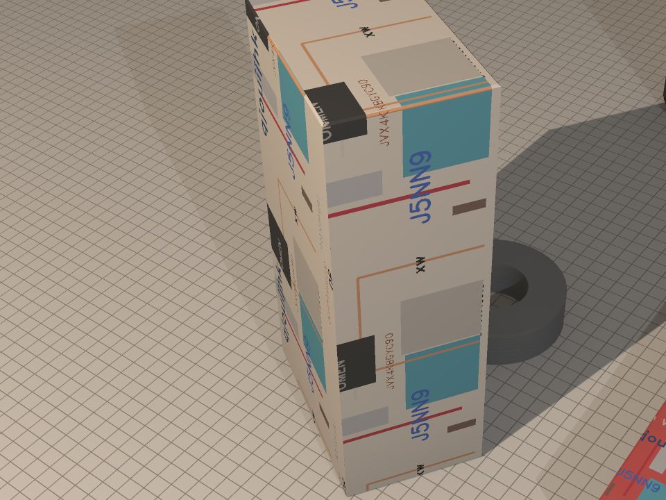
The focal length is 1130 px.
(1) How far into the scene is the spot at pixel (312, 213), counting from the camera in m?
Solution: 0.392 metres
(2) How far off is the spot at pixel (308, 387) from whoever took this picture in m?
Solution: 0.487 metres
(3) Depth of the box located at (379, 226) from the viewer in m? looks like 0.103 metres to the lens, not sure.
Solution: 0.38 metres
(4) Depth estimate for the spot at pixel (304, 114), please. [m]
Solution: 0.366 metres
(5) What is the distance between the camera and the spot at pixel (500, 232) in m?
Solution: 0.59 metres
